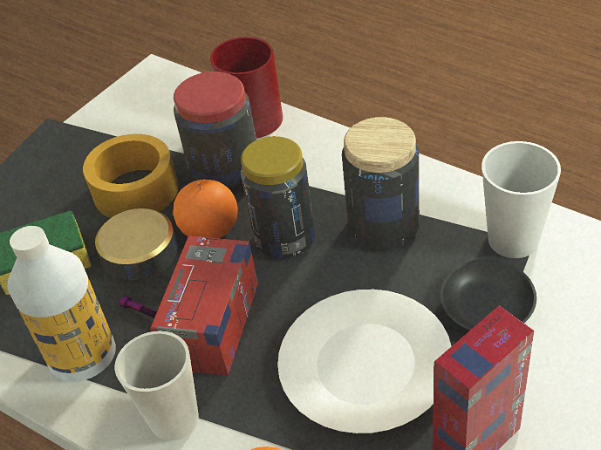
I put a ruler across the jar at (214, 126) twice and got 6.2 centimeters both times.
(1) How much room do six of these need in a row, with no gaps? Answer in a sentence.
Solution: It works out to 37.2 centimeters.
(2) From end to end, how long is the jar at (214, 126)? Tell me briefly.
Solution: 10.2 centimeters end to end.
